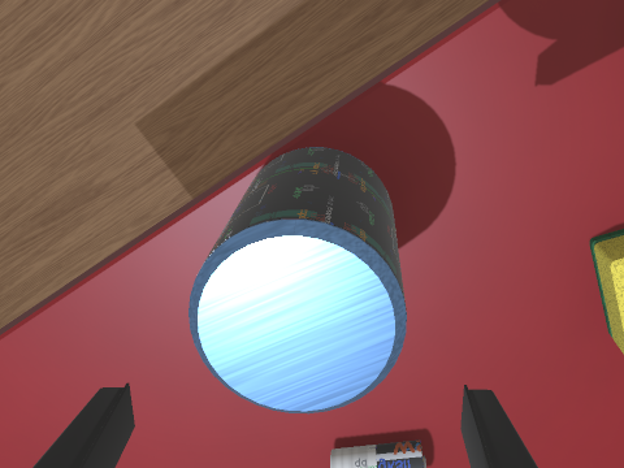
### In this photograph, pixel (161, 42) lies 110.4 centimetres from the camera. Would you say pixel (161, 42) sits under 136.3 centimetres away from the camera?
Yep

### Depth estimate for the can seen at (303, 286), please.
Approximately 20.8 centimetres

